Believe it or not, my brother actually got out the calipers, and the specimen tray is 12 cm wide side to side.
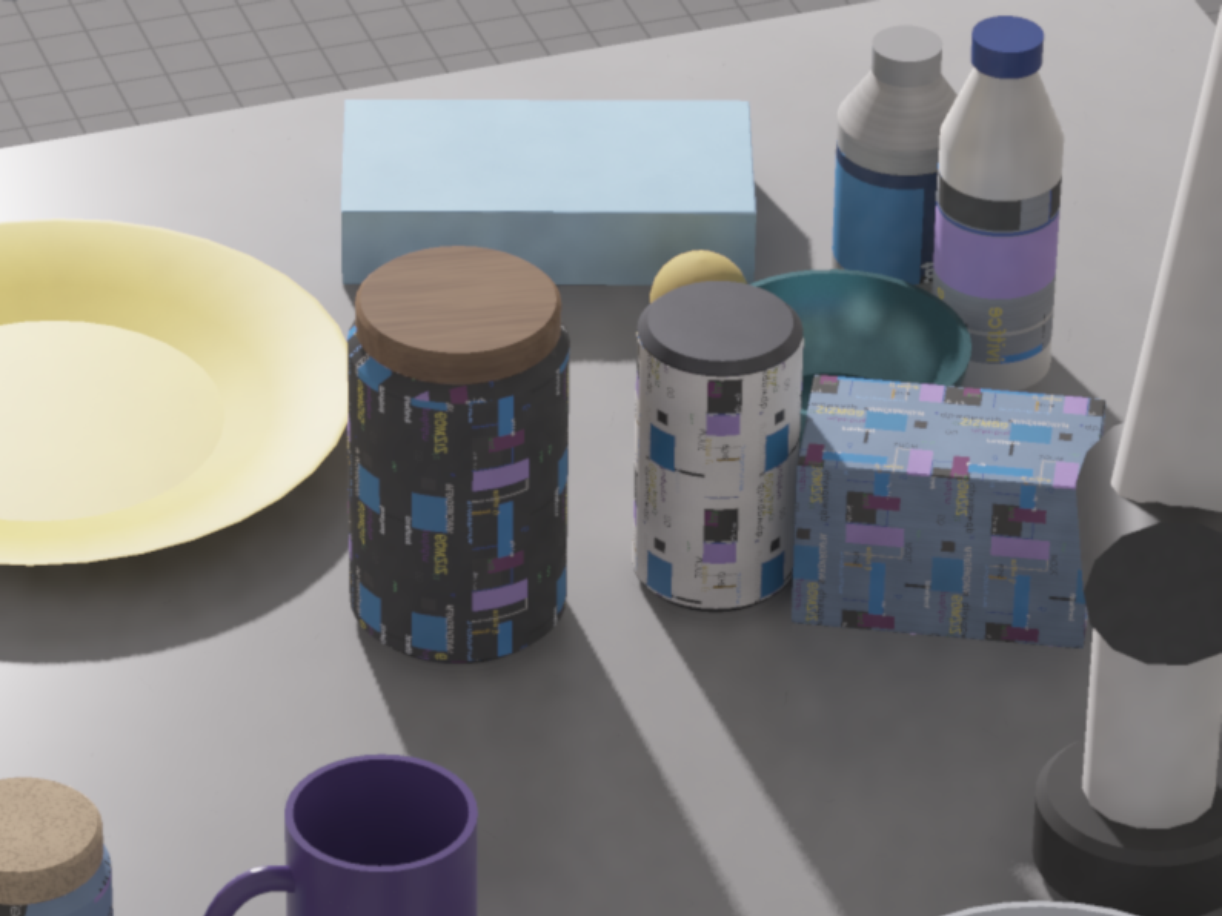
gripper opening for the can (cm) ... 7
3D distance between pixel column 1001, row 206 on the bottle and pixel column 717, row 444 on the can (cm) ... 20
